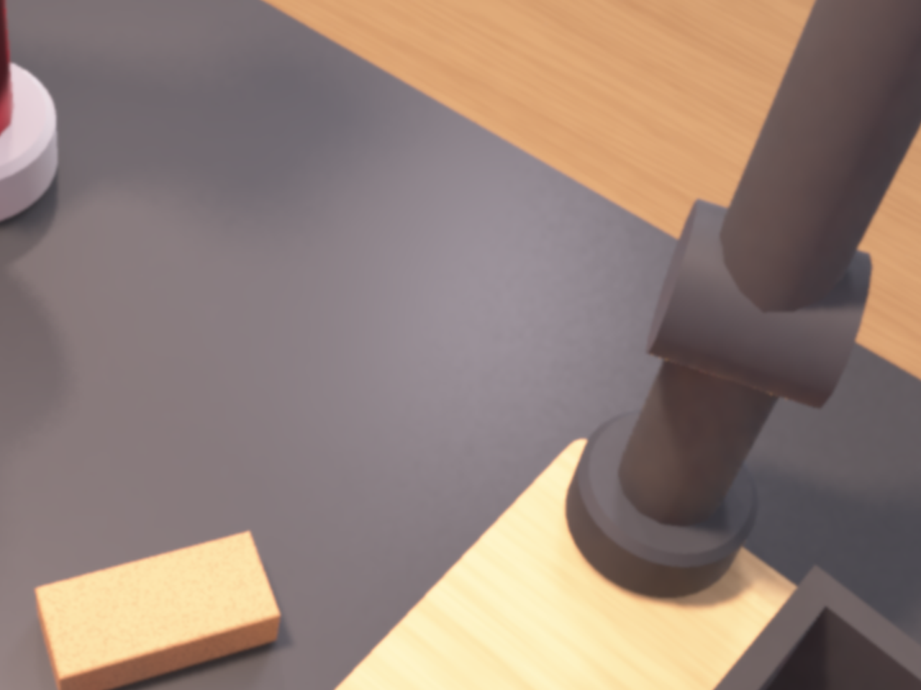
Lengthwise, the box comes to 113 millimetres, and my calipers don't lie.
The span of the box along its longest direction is 113 millimetres.
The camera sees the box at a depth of 782 millimetres.
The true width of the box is 58 millimetres.
